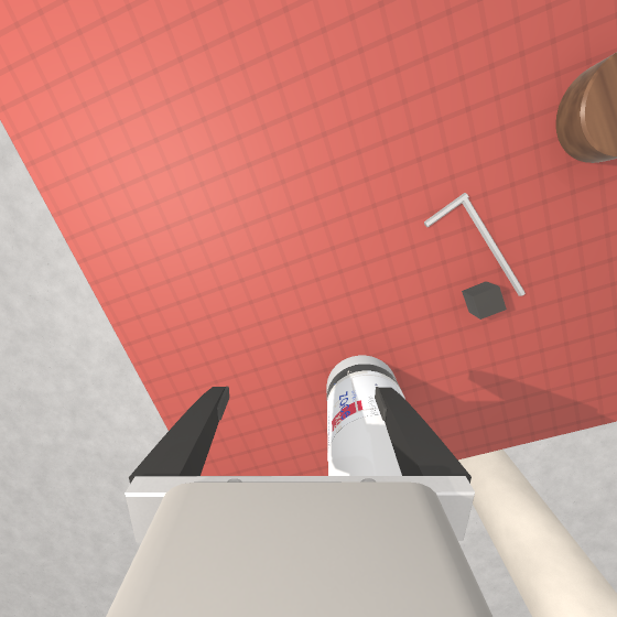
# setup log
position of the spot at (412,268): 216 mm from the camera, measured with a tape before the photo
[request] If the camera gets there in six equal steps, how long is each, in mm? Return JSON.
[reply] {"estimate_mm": 36}
